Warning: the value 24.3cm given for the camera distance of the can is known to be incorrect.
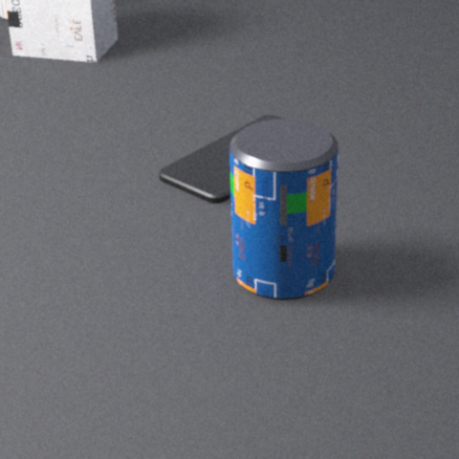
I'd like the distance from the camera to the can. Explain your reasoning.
Real size ≈ 12.7 cm
Opposite edges: (284, 119), (284, 299)
Size in pixels = 299 − 119 = 180 px
Focal length ≈ 1060 px
Distance from the camera = focal length × real size / size in pixels = 1060 × 12.7 / 180 = 74.8 cm
